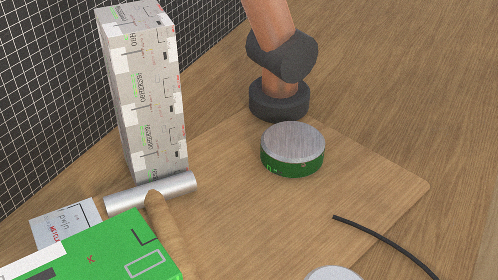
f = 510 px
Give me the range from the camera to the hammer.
573mm

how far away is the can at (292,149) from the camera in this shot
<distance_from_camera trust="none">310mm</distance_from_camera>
646mm

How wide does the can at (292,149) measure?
81mm

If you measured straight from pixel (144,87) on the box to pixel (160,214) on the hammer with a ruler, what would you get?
144mm

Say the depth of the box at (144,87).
549mm

